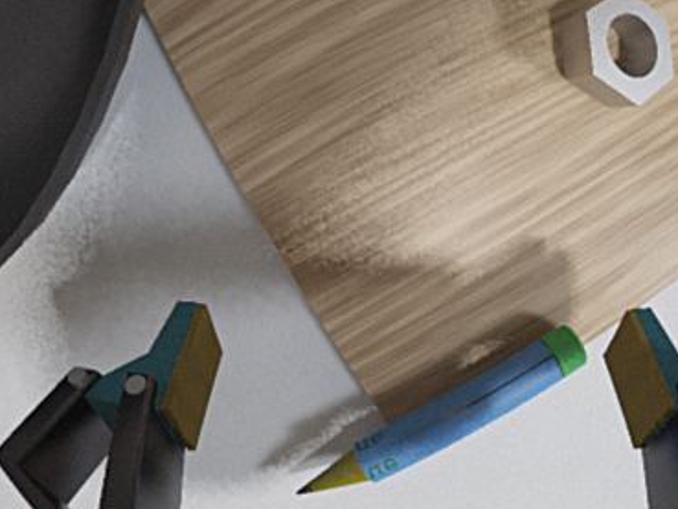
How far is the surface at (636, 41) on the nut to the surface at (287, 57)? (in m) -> The Euclidean distance from the surface at (636, 41) on the nut to the surface at (287, 57) measures 0.11 meters.
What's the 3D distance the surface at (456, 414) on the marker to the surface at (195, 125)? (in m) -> The direct distance between the surface at (456, 414) on the marker and the surface at (195, 125) works out to 0.117 meters.
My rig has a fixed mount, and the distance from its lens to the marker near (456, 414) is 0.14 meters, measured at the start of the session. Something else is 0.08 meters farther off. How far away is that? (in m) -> That comes to 0.22 meters.
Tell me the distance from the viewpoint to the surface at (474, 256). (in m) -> The scene depth at the surface at (474, 256) is 0.143 meters.
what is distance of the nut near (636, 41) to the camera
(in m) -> Seen from the camera, the nut near (636, 41) lies at a depth of 0.12 meters.
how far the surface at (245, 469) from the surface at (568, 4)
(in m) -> Measured point to point, the surface at (245, 469) and the surface at (568, 4) are 0.198 meters apart.
